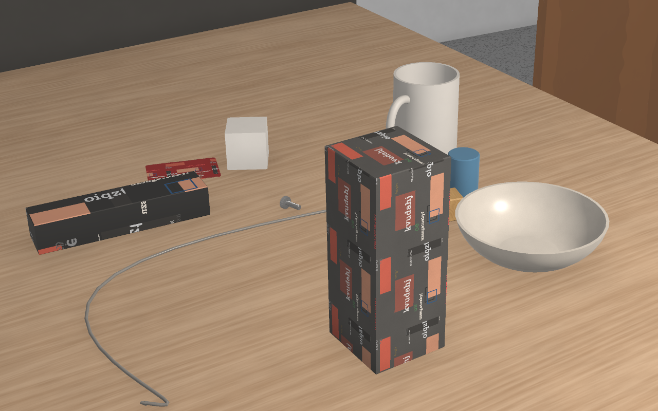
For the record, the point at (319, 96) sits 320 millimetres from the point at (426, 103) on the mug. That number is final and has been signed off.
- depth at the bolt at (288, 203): 1339 millimetres
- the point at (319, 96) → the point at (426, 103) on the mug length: 320 millimetres
